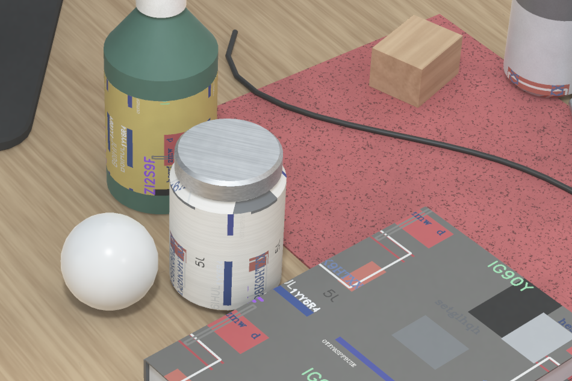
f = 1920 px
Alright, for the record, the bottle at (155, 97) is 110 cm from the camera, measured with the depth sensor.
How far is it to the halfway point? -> 55 cm
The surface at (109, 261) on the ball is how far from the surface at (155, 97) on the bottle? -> 10.6 cm
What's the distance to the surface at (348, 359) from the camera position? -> 103.7 cm
